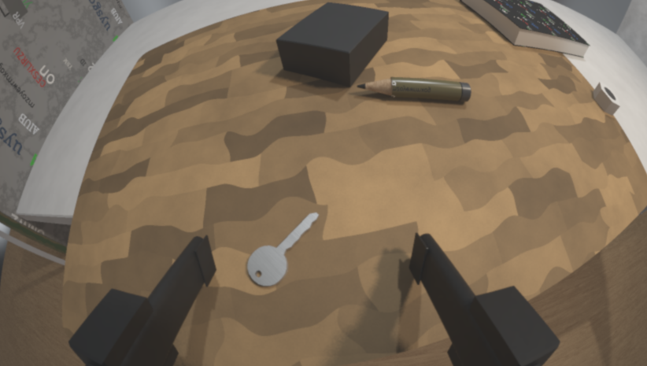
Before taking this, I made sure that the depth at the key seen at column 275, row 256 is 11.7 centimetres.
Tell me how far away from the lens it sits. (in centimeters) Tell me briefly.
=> From what you told me, 11.7 centimetres.
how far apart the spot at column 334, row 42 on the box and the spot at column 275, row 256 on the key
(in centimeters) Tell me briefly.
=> Straight line: 13.9 centimetres.
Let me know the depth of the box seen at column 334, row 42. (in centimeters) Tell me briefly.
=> 15.2 centimetres from the camera.
